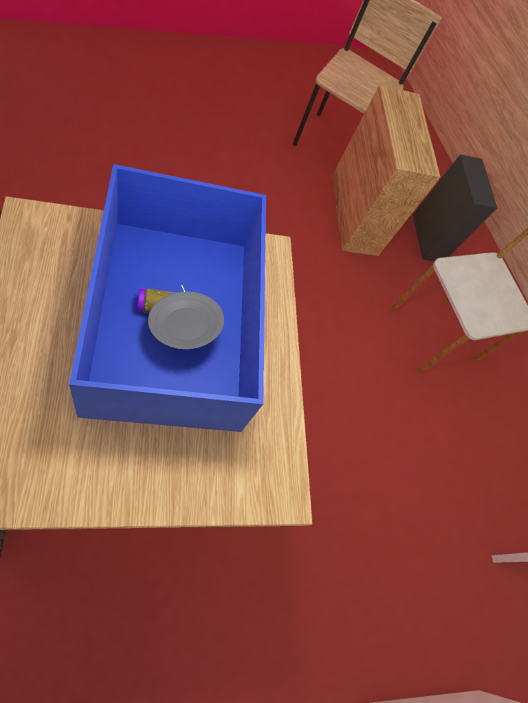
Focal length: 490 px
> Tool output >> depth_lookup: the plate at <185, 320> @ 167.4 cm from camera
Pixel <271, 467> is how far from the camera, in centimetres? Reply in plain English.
164.1 cm.
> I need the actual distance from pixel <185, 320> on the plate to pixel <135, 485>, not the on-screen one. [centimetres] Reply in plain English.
56.3 cm
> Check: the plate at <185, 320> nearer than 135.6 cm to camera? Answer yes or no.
no
